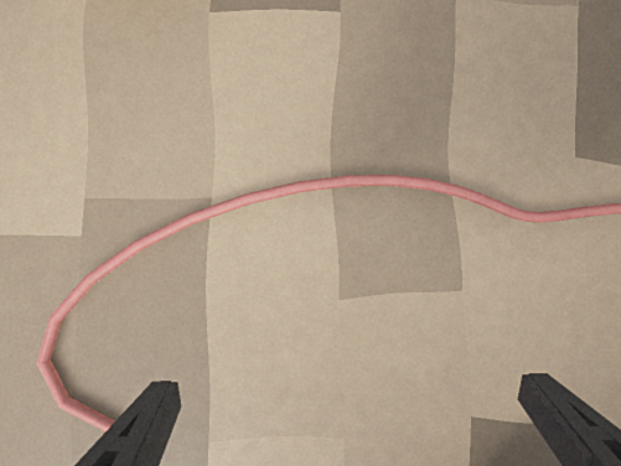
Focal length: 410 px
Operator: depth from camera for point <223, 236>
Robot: 176 millimetres.
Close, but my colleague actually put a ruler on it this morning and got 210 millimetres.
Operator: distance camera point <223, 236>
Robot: 210 millimetres.
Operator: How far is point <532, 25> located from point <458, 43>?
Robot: 43 millimetres.
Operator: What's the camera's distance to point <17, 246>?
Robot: 206 millimetres.
